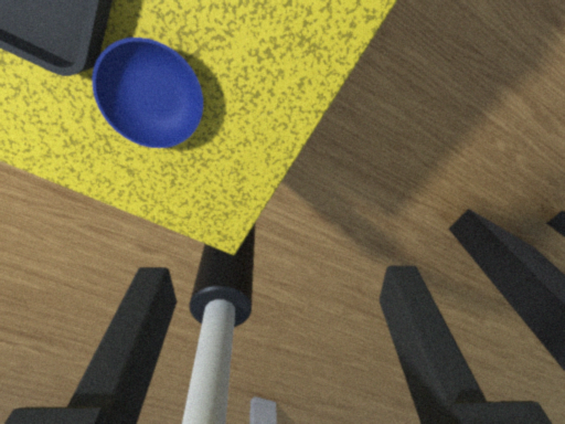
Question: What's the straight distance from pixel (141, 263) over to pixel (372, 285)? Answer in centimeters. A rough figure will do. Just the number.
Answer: 103

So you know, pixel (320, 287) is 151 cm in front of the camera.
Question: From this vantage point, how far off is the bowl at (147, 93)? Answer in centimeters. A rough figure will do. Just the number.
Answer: 33

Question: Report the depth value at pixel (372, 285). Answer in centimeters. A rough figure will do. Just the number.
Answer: 152

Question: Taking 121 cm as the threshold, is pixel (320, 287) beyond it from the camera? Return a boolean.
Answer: true

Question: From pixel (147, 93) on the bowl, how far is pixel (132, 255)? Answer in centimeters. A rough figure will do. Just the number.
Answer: 118

